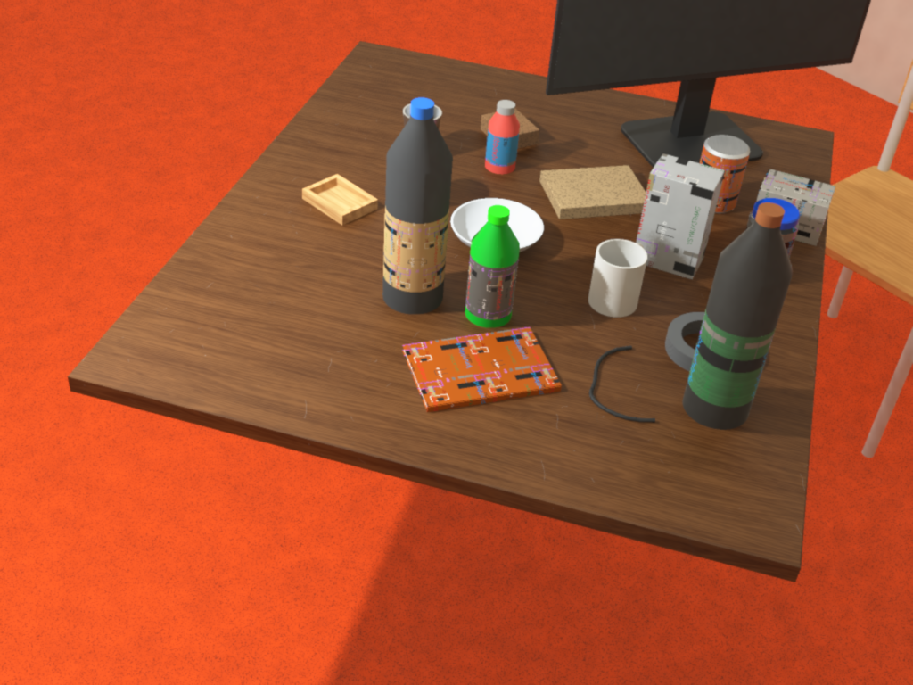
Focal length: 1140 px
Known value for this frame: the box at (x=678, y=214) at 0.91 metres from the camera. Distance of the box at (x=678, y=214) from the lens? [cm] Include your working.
Distance from the camera ≈ 91.0 cm (from the question)
No estimate is needed, so the answer is 91.0 cm.
